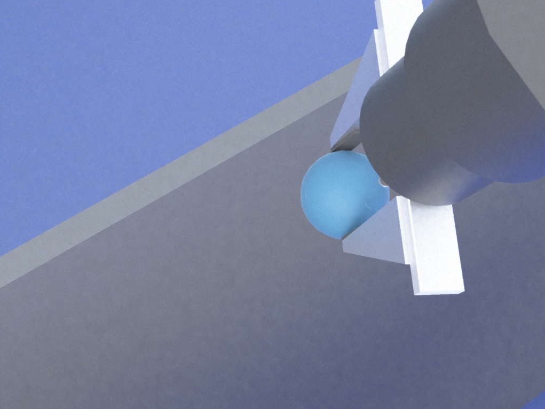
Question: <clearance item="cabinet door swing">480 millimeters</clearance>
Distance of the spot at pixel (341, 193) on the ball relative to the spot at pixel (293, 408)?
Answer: ~559 millimeters

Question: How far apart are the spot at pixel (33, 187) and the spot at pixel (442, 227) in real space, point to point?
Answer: ~1376 millimeters

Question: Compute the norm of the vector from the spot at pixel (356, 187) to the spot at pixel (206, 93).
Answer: ~1387 millimeters

